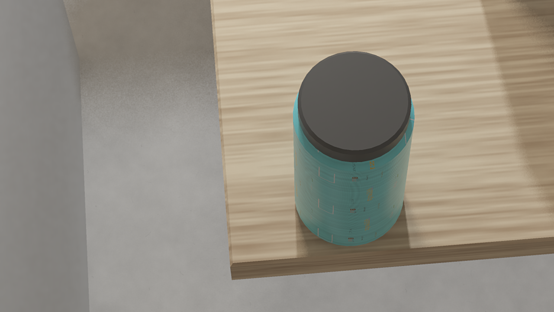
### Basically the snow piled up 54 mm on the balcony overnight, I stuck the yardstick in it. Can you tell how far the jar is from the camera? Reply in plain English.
In camera coordinates, the jar has a depth of 976 mm.

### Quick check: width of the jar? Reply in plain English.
Measured across, the jar comes to 69 mm.

